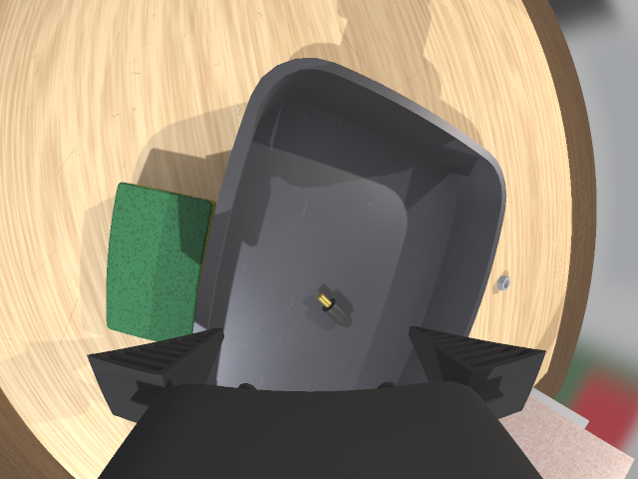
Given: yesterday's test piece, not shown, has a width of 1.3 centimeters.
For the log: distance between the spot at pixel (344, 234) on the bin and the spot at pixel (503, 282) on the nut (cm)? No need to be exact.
21 centimeters

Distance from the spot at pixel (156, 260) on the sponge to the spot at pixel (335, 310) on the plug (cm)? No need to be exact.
12 centimeters

